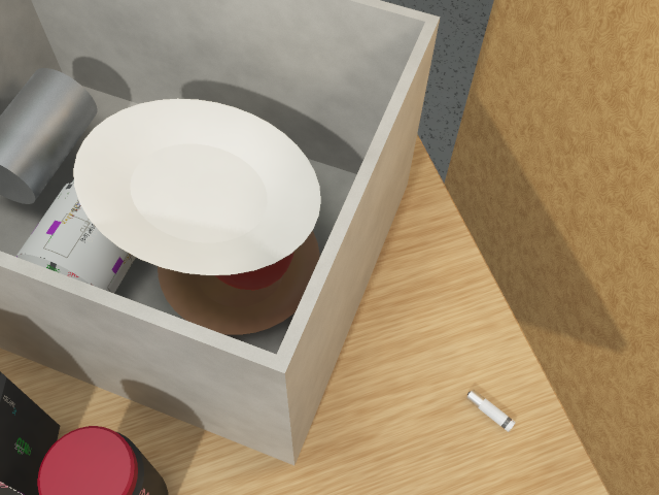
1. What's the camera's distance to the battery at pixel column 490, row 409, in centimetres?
60.3
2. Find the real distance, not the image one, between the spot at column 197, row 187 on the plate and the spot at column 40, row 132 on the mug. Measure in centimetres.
17.5
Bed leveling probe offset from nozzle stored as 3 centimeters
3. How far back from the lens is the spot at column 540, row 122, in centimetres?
101
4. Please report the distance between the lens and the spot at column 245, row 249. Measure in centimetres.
52.8
